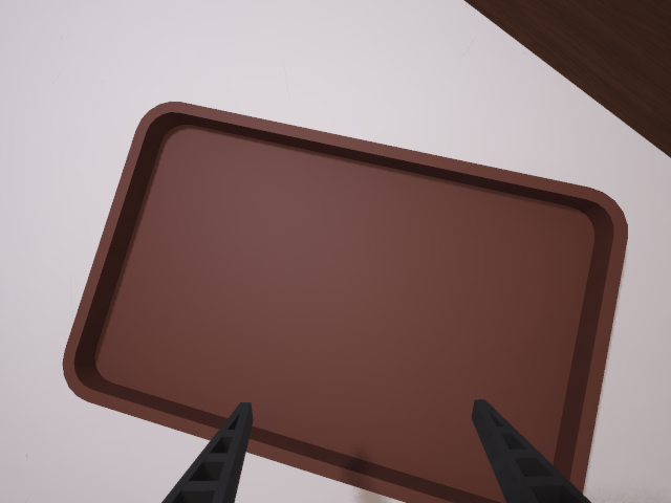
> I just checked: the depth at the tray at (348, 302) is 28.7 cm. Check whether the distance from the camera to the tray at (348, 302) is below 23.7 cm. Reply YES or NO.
NO.
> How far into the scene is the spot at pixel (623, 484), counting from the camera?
25.9 cm.
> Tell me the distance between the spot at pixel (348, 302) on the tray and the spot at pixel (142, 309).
17.4 cm.
